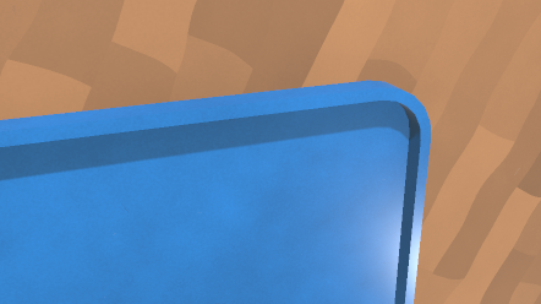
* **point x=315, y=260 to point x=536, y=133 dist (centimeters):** 11.3
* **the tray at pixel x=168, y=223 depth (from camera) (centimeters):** 16.1
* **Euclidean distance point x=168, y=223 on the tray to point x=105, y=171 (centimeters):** 2.8
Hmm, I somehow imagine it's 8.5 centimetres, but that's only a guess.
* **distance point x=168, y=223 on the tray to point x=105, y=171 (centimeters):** 2.8
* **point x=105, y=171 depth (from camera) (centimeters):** 14.8
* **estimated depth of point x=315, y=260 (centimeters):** 18.7
